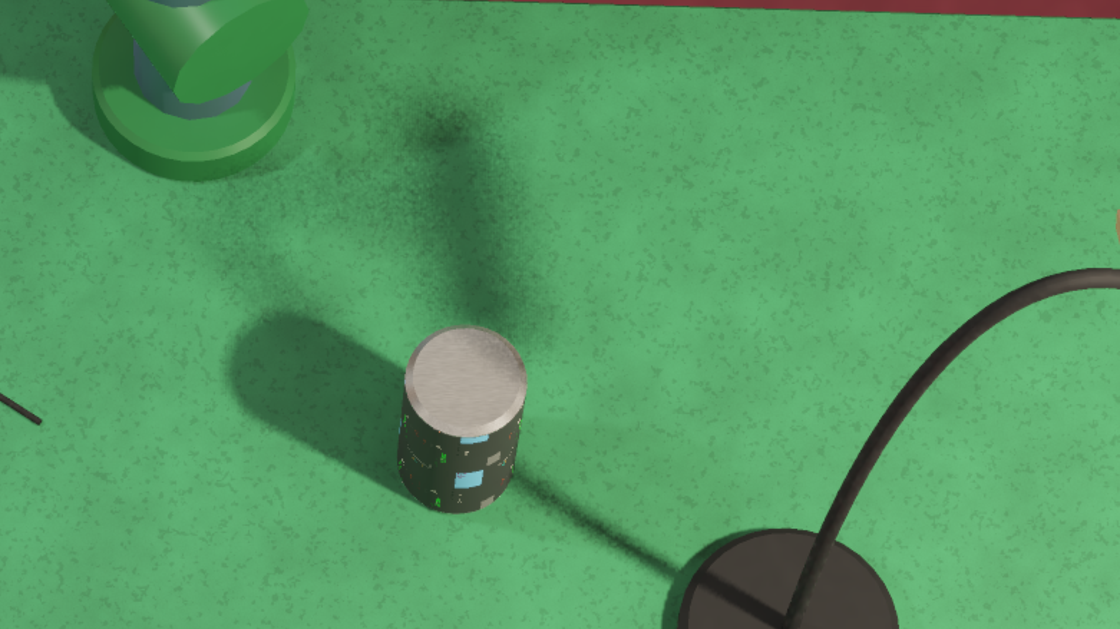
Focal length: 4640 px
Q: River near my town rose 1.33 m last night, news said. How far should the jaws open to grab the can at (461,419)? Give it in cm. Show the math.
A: Distance ≈ 249.7 cm
Endpoints: (402, 411), (520, 426)
Apparent size = sqrt((520 - 402)^2 + (426 - 411)^2) = 119 px
Actual size = distance * apparent size / focal length = 249.7 * 119 / 4640 = 6.4 cm
